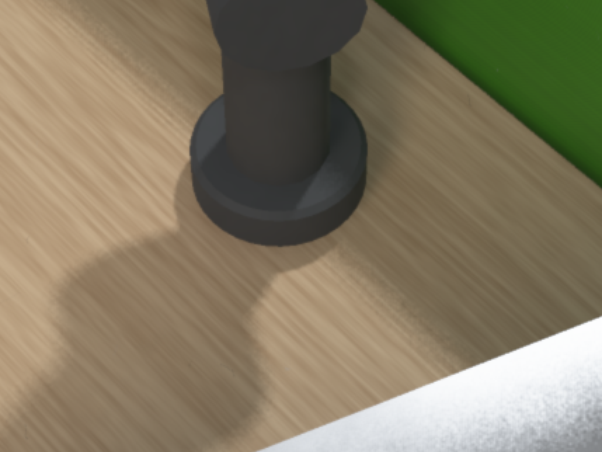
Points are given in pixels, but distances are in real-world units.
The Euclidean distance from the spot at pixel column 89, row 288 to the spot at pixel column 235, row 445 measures 5.4 inches.
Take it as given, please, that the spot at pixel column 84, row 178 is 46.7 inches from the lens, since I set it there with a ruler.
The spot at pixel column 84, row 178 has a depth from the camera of 46.7 inches.
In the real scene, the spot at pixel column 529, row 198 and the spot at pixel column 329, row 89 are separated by 5.9 inches, point to point.
